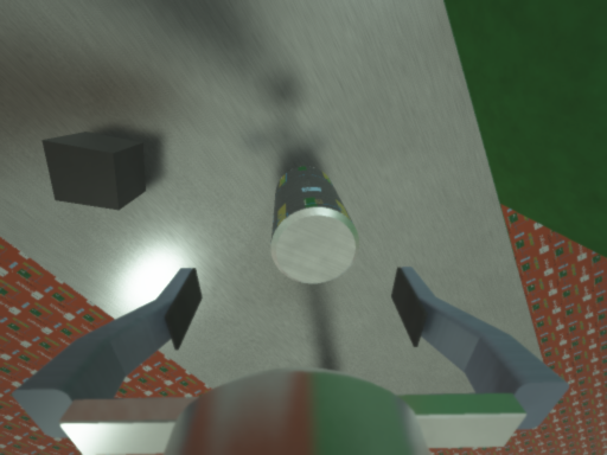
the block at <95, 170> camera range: 22.2 cm
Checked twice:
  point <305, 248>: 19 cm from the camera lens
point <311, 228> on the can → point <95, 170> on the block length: 19.3 cm
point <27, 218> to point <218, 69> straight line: 27.1 cm
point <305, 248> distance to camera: 19 cm
